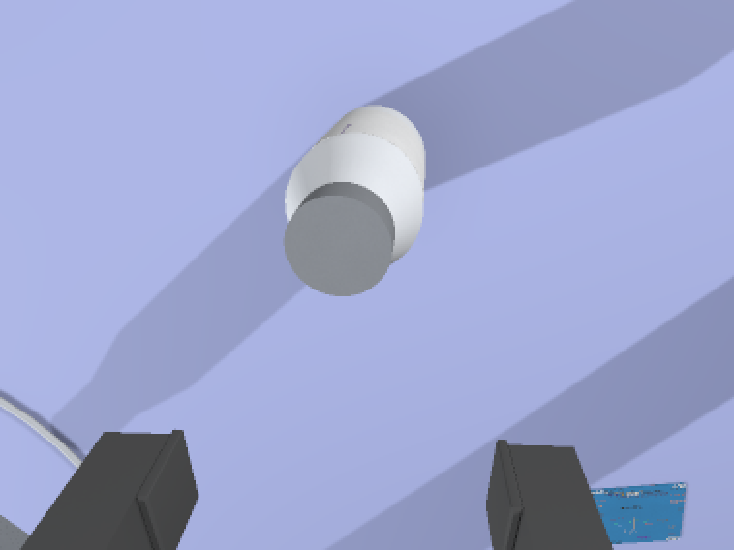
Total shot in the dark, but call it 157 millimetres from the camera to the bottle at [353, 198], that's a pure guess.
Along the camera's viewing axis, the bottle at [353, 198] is 135 millimetres out.
